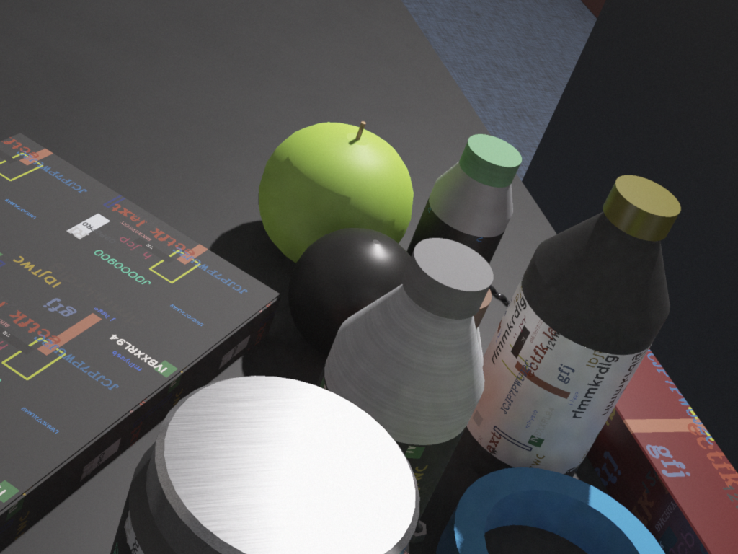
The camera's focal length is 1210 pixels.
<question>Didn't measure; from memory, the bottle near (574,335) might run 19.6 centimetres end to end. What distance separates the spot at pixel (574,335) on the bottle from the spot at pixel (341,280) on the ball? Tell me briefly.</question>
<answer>About 11.5 centimetres apart.</answer>
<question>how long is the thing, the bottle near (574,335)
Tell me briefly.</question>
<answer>Around 14.8 centimetres long.</answer>
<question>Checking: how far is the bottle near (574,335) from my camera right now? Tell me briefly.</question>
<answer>Close to 52.4 centimetres.</answer>
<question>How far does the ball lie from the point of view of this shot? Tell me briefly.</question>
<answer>57.2 centimetres from the camera.</answer>
